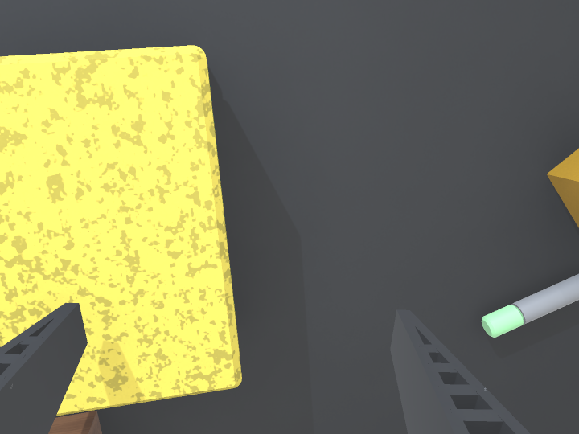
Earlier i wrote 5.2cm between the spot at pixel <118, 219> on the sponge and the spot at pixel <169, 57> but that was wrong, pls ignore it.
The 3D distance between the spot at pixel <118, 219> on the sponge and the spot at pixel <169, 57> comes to 4.1cm.
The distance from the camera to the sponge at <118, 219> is 11.6cm.
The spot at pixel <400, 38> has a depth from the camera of 15cm.
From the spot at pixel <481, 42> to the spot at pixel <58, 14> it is 13.1cm.
